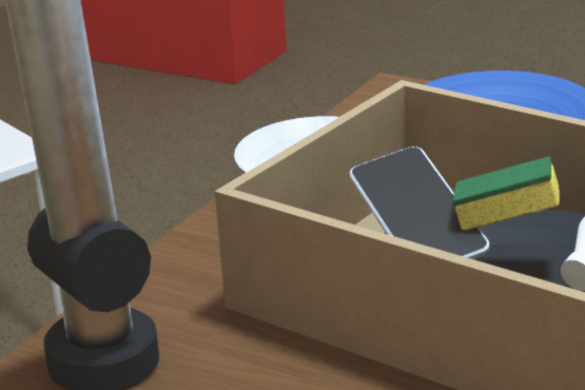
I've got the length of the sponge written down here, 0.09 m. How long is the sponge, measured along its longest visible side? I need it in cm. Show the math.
Actual size ≈ 9.0 cm (from the question)
There's nothing to calculate: the length is 9.0 cm.
